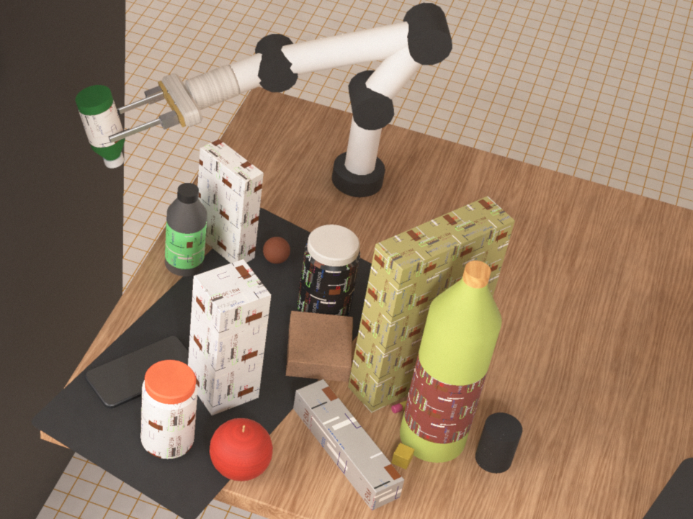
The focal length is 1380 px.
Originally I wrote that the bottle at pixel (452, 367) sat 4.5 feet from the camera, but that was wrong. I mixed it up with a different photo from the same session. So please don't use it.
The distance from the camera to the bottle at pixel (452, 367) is 5.5 feet.
